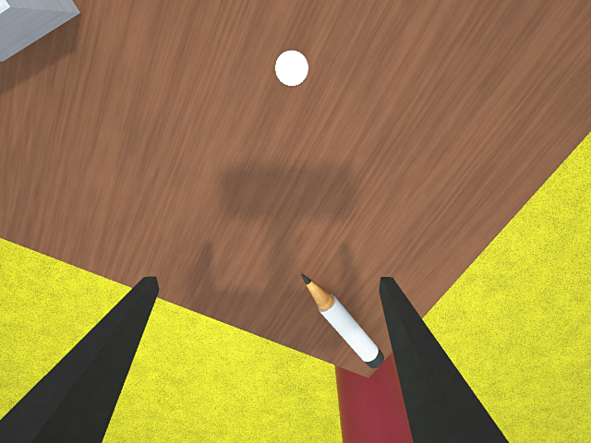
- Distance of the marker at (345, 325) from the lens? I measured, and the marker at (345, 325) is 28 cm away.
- 28 cm
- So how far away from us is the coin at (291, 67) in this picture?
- about 20.8 cm
